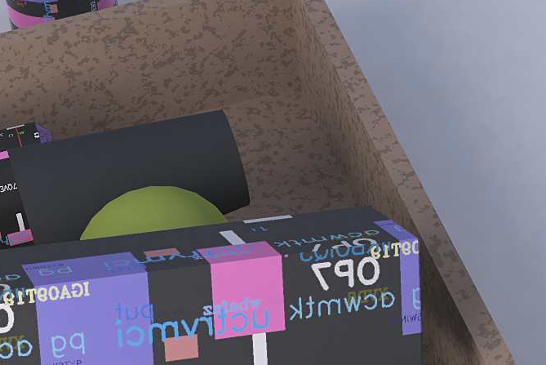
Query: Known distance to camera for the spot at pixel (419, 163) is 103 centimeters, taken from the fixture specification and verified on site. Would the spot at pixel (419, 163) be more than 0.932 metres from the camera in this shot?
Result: Yes
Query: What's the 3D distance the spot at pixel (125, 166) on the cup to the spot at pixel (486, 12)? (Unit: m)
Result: About 0.311 metres
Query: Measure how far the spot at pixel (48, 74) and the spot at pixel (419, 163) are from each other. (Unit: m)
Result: About 0.2 metres
